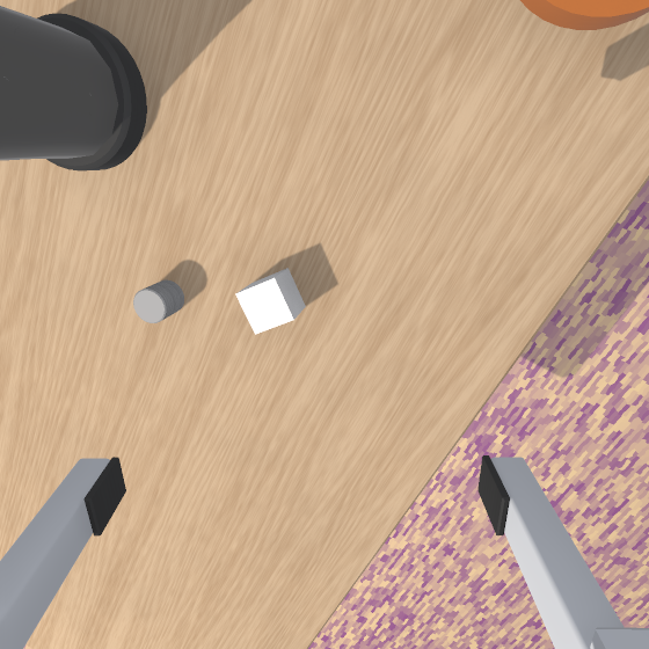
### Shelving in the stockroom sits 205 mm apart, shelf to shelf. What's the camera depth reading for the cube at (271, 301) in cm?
29.5 centimeters

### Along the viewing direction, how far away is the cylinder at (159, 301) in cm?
31.6 centimeters

